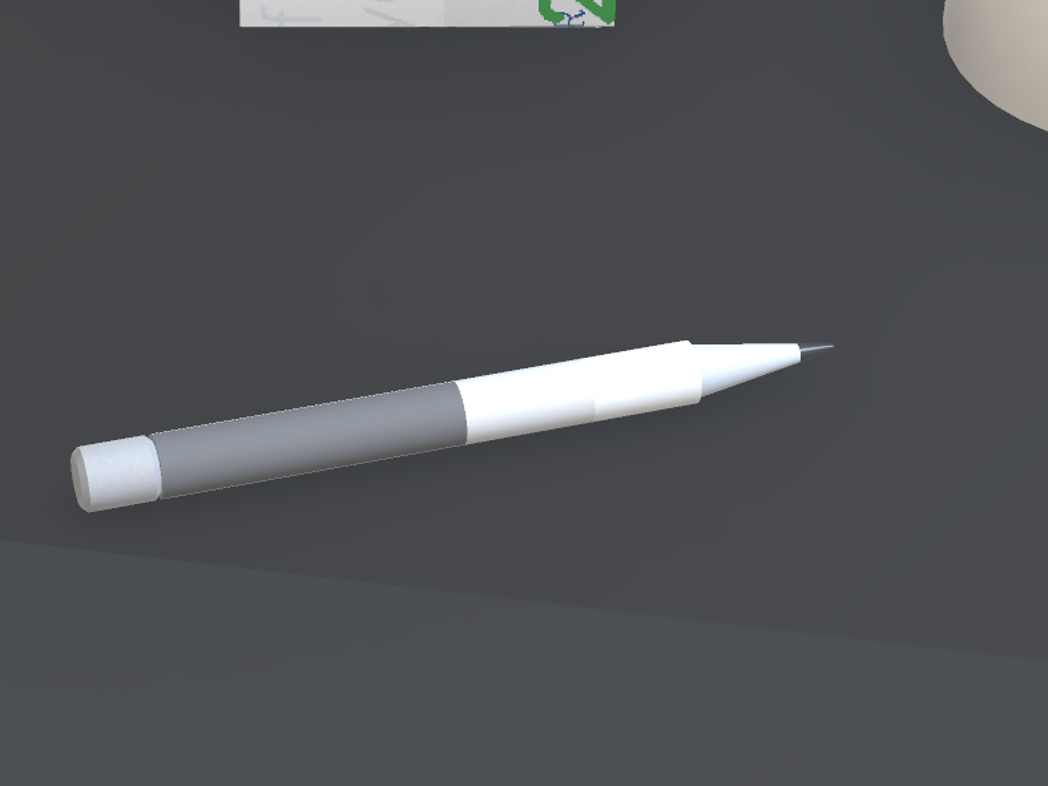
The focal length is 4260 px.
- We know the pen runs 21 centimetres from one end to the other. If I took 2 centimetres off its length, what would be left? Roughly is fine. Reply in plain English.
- It works out to 19 centimetres.
